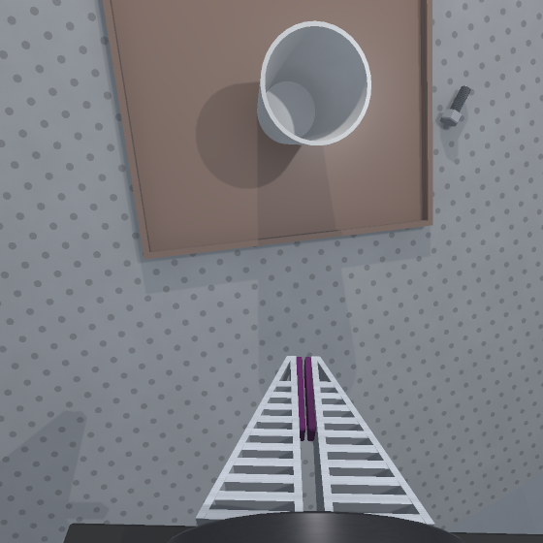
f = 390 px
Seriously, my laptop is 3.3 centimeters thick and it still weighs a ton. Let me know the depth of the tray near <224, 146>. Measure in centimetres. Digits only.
33.8
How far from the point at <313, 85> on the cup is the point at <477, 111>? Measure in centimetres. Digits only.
17.7
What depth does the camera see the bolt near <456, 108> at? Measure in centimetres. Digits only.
36.4
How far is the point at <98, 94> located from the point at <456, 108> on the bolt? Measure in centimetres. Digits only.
32
